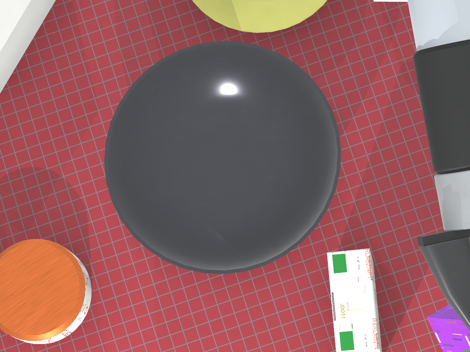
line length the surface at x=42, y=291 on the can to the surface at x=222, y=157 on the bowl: 0.19m.
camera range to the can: 1.45m.
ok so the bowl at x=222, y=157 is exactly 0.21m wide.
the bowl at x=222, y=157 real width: 0.21m.
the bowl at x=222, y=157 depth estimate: 1.62m.
